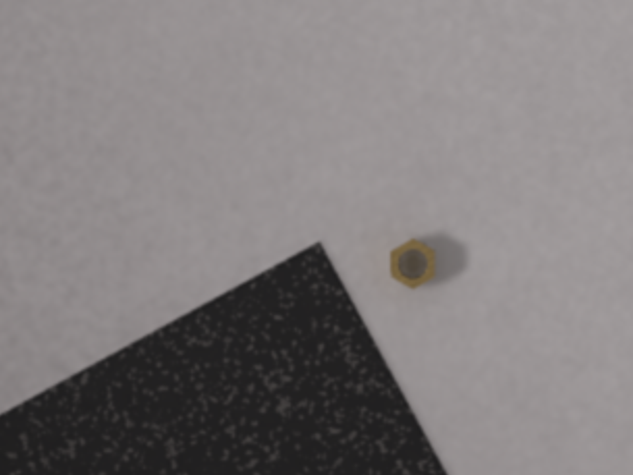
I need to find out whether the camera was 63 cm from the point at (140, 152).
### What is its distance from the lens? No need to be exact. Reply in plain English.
20 cm or so.

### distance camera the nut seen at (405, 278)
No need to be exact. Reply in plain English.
Around 19 cm.

